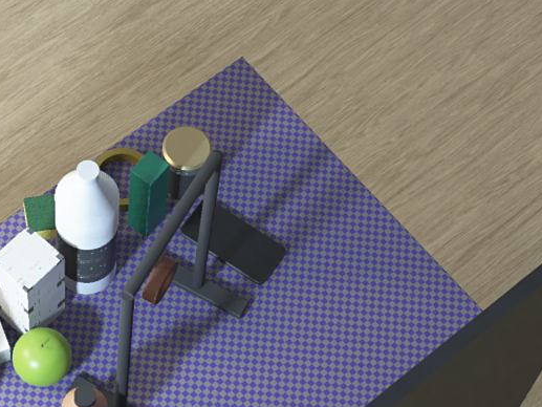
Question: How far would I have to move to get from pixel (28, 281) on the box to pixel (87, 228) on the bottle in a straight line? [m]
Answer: 0.11m

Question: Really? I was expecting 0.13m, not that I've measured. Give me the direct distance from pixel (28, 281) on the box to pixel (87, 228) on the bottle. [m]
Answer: 0.11m

